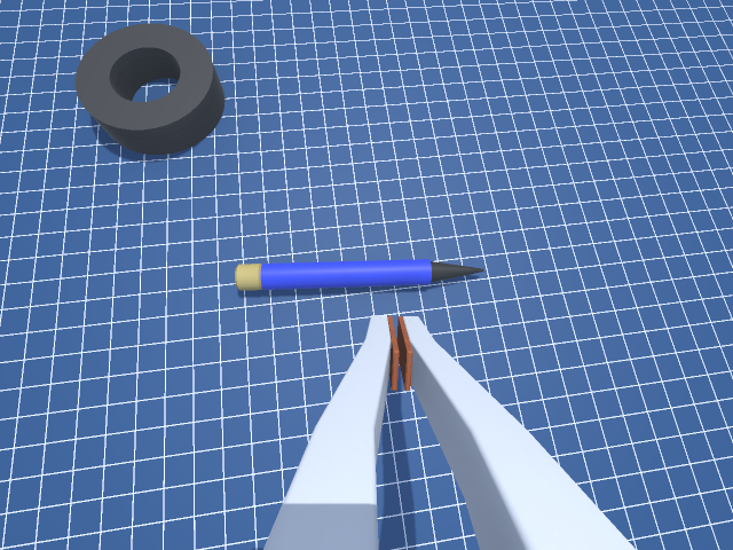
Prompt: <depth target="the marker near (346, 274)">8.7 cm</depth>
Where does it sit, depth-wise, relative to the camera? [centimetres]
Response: 8.7 cm.

